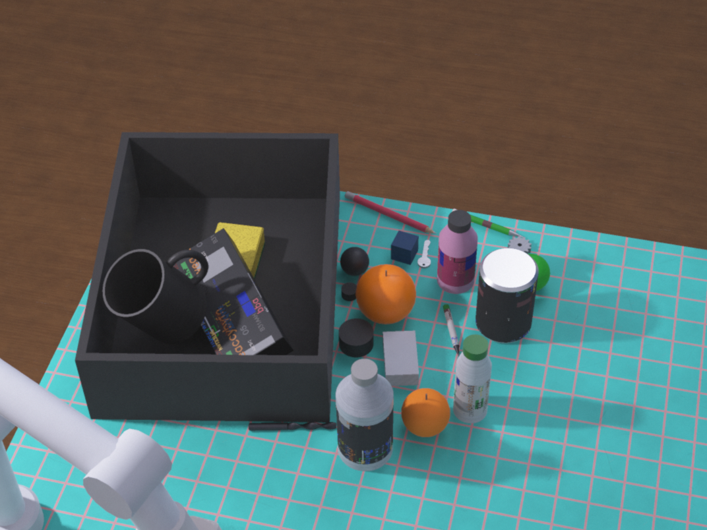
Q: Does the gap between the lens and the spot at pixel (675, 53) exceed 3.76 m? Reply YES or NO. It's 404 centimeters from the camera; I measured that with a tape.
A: YES
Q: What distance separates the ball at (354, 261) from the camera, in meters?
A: 2.31 m
